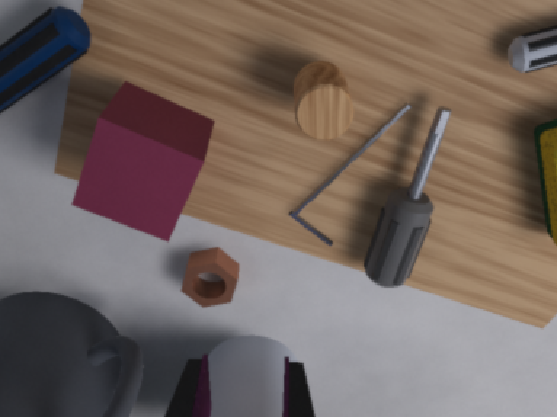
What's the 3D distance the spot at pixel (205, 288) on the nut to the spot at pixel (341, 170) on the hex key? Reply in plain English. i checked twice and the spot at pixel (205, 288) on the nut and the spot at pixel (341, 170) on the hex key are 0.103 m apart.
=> Measured point to point, the spot at pixel (205, 288) on the nut and the spot at pixel (341, 170) on the hex key are 0.103 m apart.
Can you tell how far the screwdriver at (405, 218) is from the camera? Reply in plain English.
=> In camera coordinates, the screwdriver at (405, 218) has a depth of 0.267 m.
